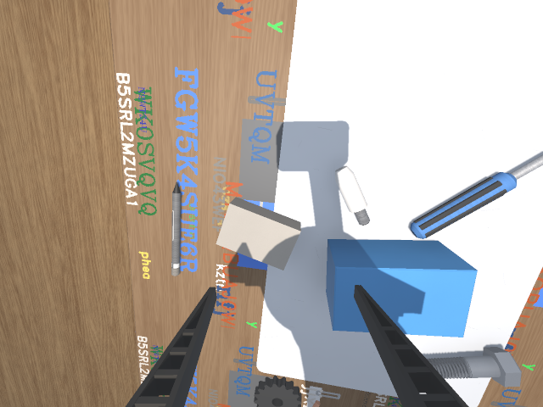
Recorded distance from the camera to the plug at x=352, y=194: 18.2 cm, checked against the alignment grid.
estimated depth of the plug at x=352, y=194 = 18.2 cm
